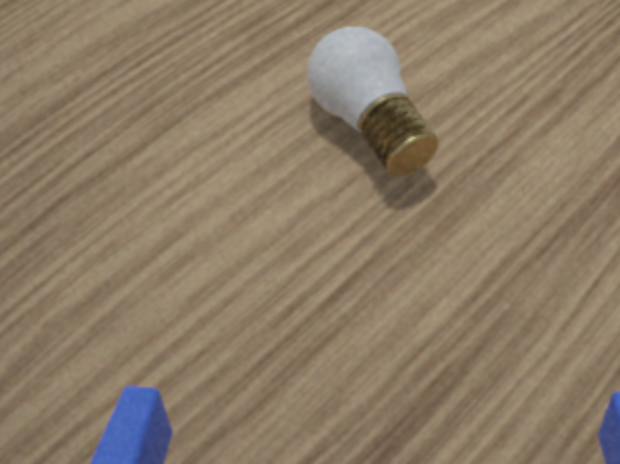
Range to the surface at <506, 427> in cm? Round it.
24
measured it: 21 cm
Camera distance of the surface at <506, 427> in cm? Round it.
21
